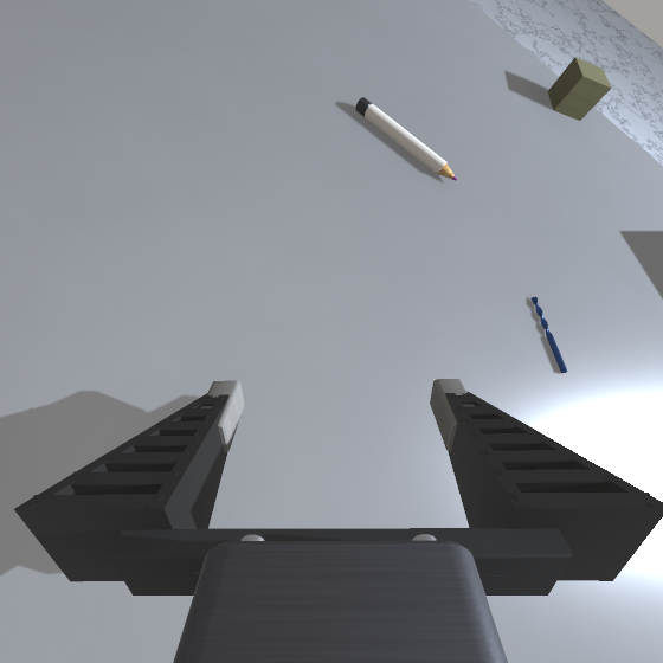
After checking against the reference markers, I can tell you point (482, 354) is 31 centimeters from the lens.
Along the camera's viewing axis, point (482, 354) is 31 centimeters out.
